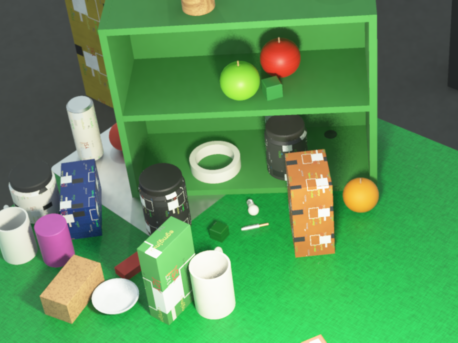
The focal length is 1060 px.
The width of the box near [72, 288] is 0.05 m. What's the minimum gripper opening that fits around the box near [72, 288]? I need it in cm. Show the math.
Physical size = 5.0 cm (given)
There's nothing to calculate: the width is 5.0 cm.
